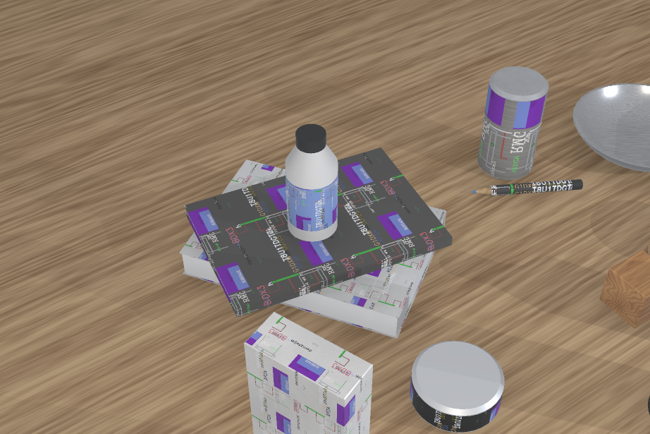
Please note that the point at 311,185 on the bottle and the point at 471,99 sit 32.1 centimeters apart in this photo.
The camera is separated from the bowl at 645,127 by 91.9 centimeters.
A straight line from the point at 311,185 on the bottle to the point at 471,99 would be 32.1 centimeters long.
